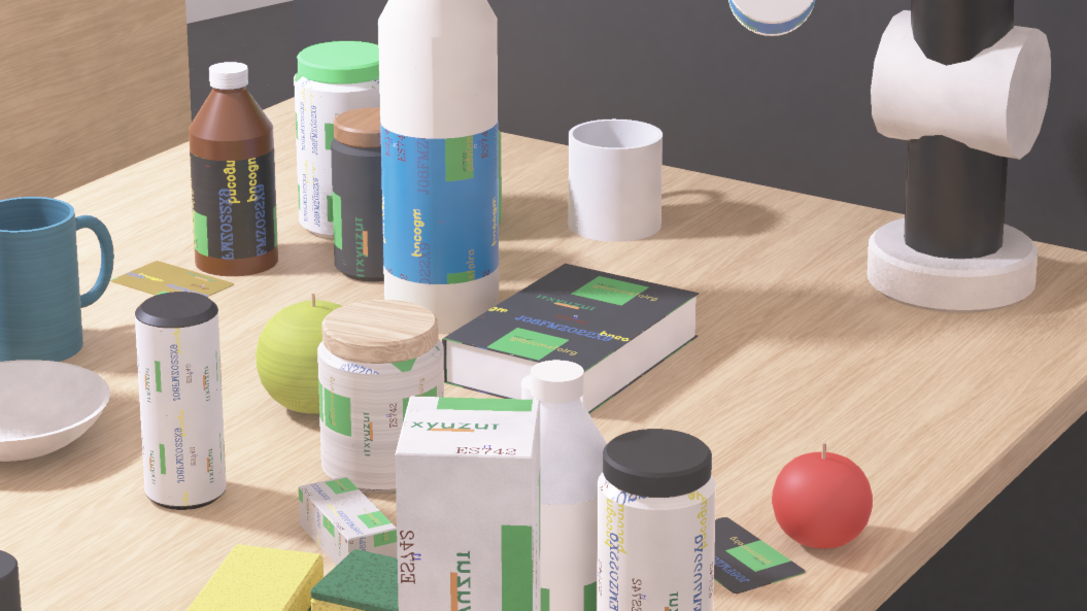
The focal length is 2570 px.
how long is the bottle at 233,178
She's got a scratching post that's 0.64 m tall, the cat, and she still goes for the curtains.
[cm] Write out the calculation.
Distance ~ 203.1 cm
Endpoints: (228, 62), (237, 275)
Size in pixels = sqrt((237 - 228)**2 + (275 - 62)**2) = 213 px
Physical size = distance * size in pixels / focal length = 203.1 * 213 / 2570 = 16.8 cm
